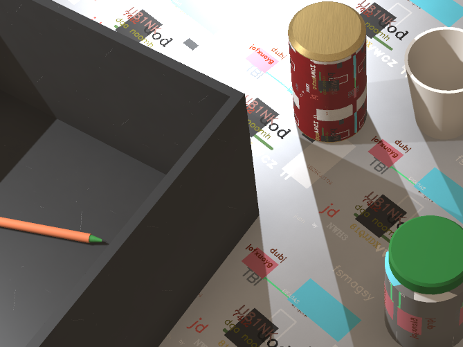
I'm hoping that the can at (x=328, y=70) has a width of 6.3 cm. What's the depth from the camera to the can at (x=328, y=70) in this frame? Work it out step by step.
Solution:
Physical size ≈ 6.5 cm
Edges: (291, 72), (366, 71)
Size in the image = sqrt((366 - 291)^2 + (72 - 71)^2) = 75 px
Focal length ≈ 1490 px
Distance from the camera = focal length * physical size / size in the image = 1490 * 6.5 / 75 = 129.1 cm
